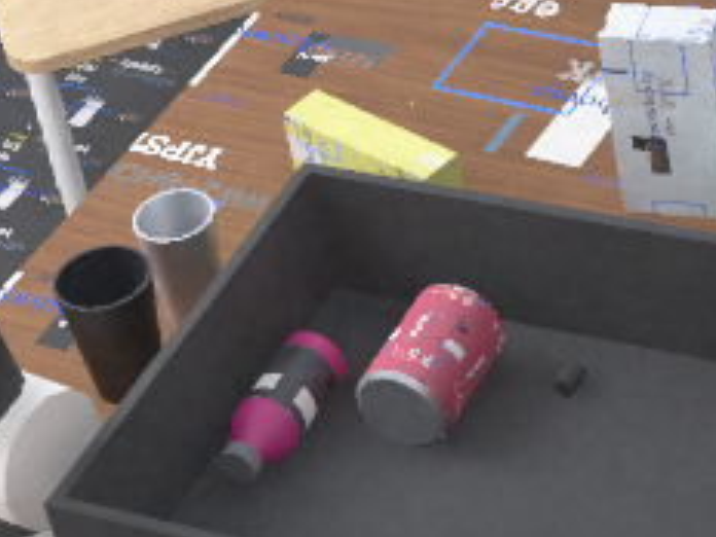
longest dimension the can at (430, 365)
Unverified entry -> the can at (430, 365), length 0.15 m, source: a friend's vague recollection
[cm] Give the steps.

Distance from the camera: about 253.5 cm
Edge pixels: (385, 432), (478, 294)
Size in the image = sqrt((478 - 385)^2 + (432 - 294)^2) = 166 px
Focal length: about 3410 px
Actual size = distance from the camera * size in the image / focal length = 253.5 * 166 / 3410 = 12.3 cm
